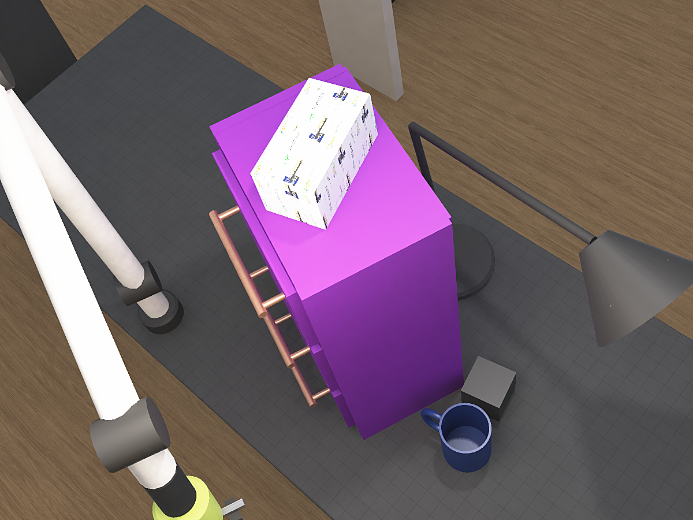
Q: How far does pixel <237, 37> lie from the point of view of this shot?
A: Close to 290.1 centimetres.
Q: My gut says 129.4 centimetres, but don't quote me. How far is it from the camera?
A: It's roughly 290.1 centimetres from the lens.
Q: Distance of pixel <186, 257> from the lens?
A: Approximately 138.5 centimetres.
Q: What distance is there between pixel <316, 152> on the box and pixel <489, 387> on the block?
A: Around 49.7 centimetres, point to point.
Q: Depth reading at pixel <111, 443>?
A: Maybe 73.4 centimetres.
